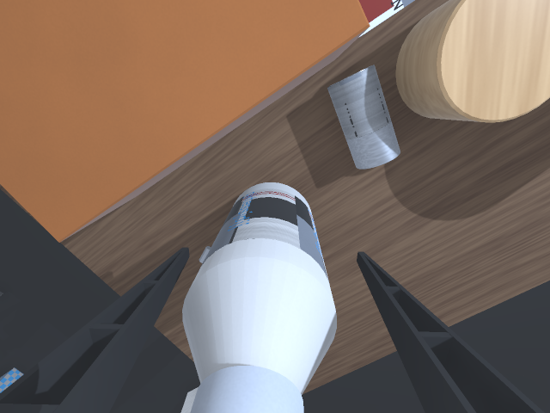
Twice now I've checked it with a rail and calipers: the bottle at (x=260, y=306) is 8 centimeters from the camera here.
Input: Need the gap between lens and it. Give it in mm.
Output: 80 millimetres
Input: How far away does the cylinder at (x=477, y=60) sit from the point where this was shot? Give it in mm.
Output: 110 millimetres
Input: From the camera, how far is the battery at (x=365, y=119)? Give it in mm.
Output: 139 millimetres
